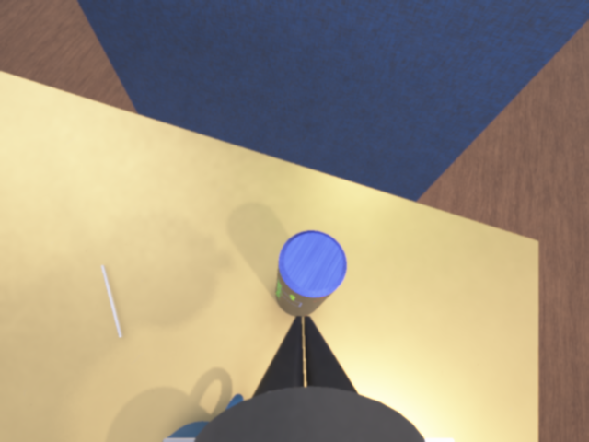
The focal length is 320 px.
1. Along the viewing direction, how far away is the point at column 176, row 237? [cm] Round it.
38 cm.
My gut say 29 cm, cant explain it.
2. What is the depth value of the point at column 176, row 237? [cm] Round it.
38 cm.
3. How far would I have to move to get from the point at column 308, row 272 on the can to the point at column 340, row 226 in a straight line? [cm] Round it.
17 cm.
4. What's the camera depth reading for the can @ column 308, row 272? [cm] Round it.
24 cm.
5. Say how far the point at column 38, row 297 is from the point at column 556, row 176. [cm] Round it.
208 cm.
